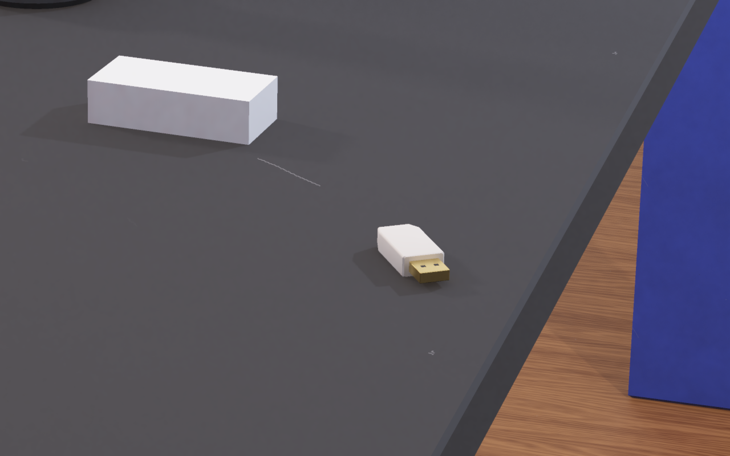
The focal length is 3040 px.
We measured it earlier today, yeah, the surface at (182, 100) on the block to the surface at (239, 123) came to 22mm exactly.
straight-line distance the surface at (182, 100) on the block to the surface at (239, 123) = 22mm.
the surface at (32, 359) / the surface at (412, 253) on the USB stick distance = 133mm.
